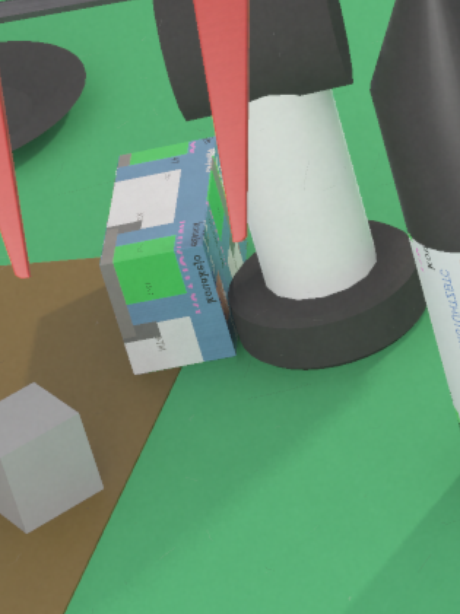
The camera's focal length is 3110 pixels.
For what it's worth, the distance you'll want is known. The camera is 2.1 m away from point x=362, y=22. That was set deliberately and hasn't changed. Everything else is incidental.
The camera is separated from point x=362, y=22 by 2.1 m.
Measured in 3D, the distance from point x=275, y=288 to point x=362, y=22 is 0.4 m.
